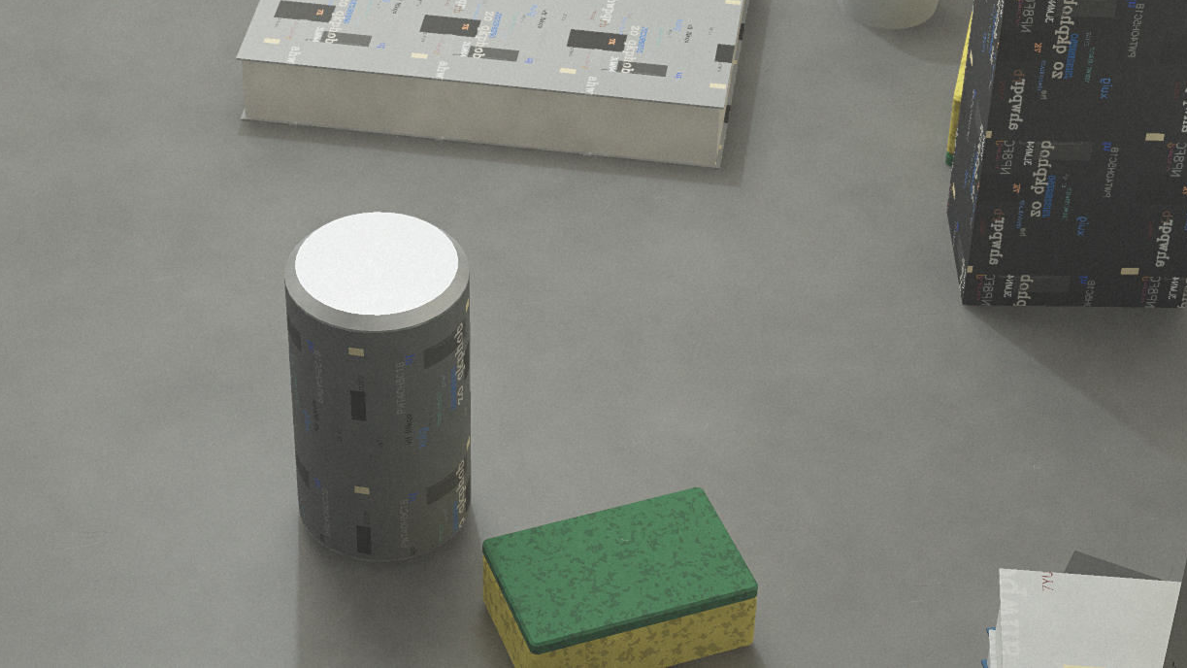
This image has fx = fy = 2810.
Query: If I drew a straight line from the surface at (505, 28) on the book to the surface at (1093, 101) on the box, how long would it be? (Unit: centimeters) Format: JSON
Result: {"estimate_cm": 28.9}
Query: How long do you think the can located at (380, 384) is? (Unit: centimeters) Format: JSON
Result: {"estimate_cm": 13.2}
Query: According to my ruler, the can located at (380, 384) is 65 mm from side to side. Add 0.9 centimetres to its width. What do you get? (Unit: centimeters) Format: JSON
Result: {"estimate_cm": 7.4}
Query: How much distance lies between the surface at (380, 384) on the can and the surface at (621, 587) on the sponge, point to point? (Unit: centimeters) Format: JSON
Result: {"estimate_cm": 11.4}
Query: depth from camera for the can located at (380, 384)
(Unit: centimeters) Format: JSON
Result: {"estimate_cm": 100.4}
